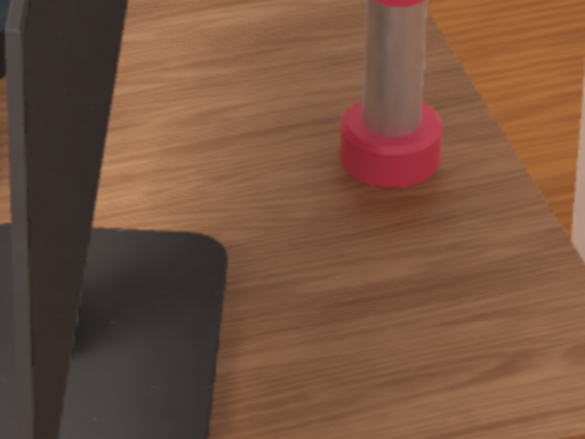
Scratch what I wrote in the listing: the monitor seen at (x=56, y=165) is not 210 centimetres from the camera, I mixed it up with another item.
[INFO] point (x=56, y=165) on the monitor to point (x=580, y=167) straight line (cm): 150
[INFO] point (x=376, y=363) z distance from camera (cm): 234
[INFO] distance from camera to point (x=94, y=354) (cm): 233
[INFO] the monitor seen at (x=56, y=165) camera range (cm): 206
